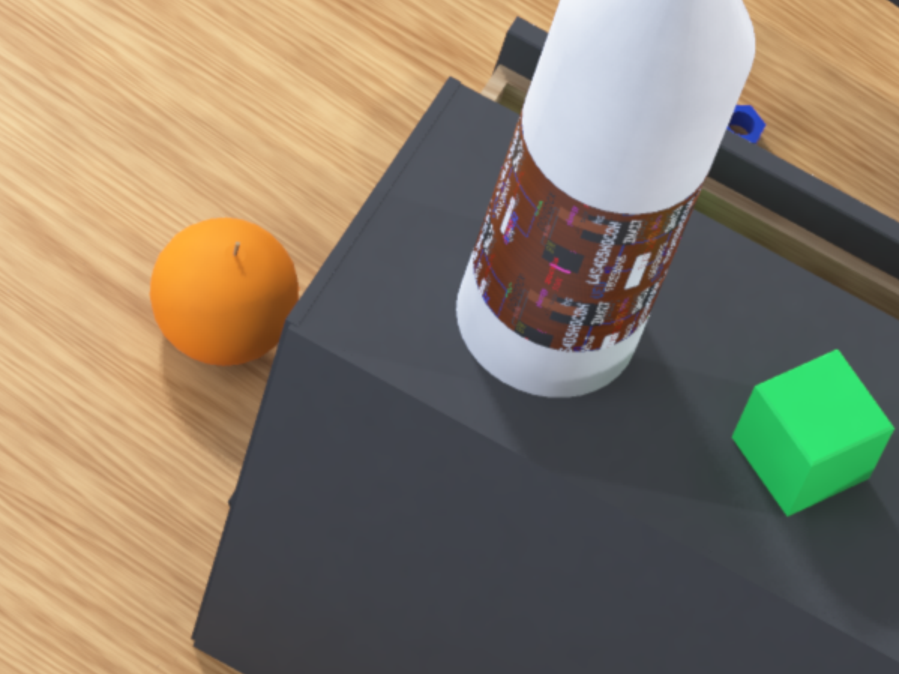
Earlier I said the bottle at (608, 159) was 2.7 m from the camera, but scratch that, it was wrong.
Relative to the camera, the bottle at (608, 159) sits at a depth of 2.1 m.
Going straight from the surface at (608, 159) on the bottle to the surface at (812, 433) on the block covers 0.2 m.
